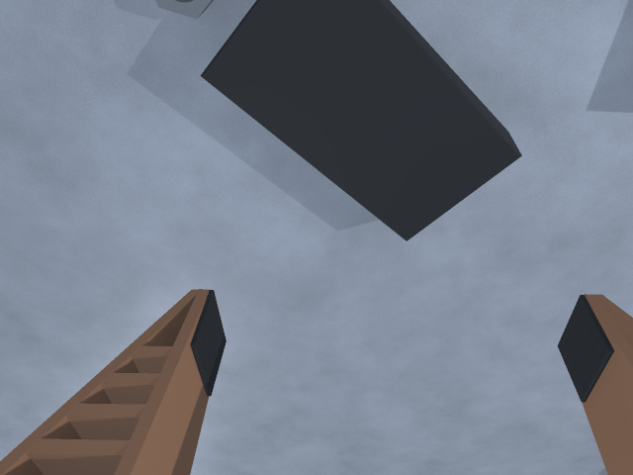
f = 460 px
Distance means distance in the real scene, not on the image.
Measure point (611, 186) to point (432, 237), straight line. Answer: 9.8 centimetres
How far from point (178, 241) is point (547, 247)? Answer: 22 centimetres
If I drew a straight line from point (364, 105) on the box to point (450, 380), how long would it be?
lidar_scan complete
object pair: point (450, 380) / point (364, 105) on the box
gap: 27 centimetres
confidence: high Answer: 27 centimetres
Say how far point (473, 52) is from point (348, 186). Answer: 8.9 centimetres
